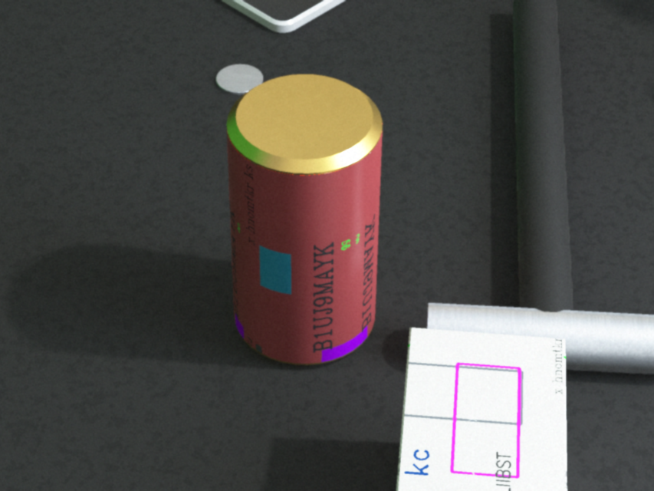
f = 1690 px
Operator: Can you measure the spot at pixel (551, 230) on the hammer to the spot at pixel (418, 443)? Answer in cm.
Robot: 19.4 cm
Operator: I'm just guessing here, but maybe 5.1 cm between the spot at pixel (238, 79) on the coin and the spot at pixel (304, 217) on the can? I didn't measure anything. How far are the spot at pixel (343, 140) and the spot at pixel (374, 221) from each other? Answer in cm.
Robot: 5.1 cm
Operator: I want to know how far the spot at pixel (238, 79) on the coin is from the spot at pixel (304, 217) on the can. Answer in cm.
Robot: 23.9 cm
